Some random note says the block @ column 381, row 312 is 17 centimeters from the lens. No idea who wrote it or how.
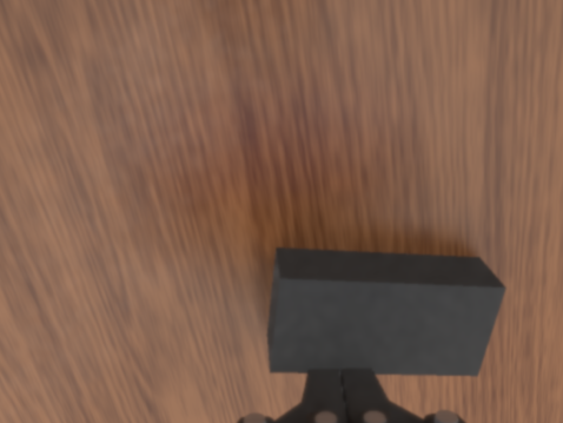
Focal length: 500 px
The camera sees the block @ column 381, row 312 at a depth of 14 centimeters.
